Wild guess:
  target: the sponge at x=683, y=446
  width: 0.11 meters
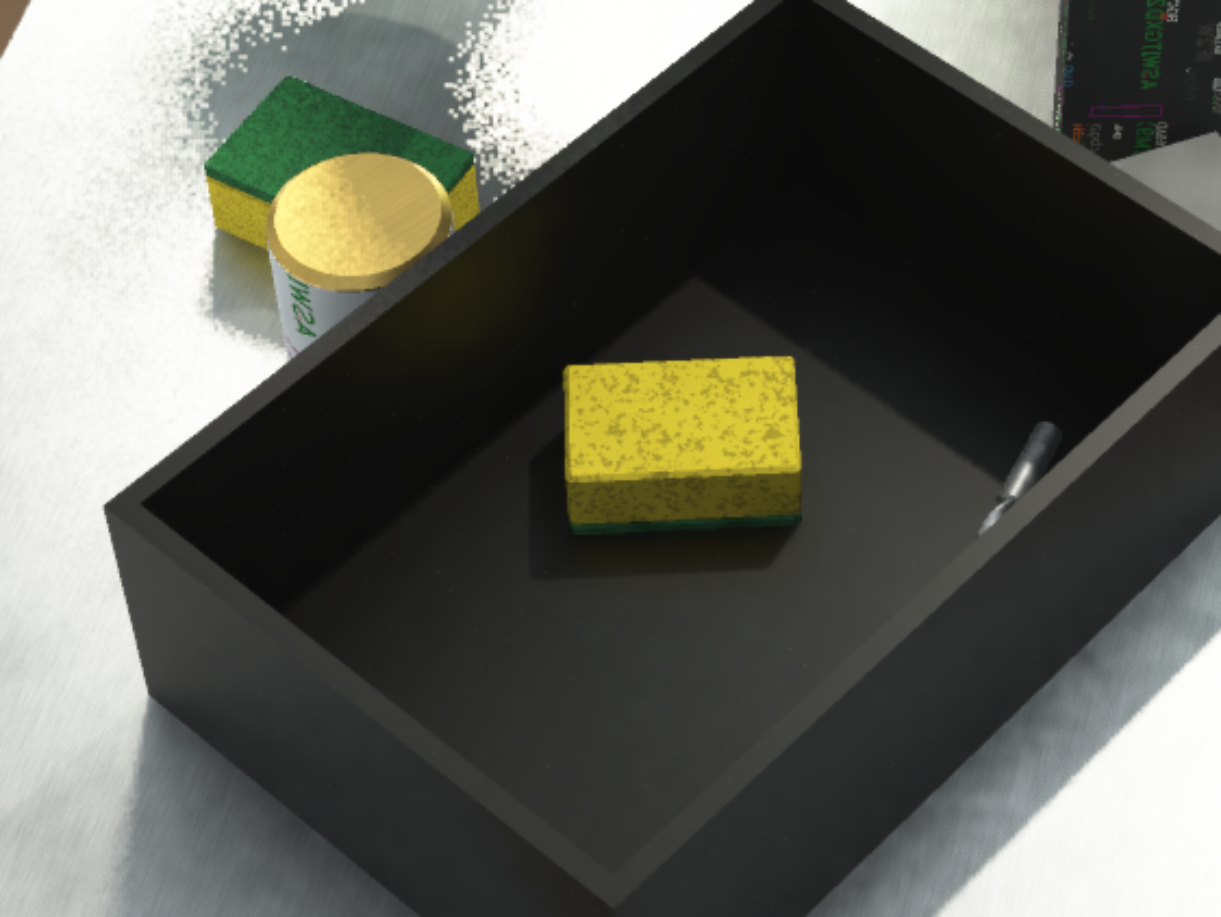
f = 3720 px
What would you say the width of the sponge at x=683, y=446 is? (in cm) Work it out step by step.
Distance ~ 148.9 cm
Endpoints: (566, 450), (798, 440)
Span in pixels = sqrt((798 - 566)**2 + (450 - 440)**2) = 232 px
Actual span = distance * span in pixels / focal length = 148.9 * 232 / 3720 = 9.3 cm
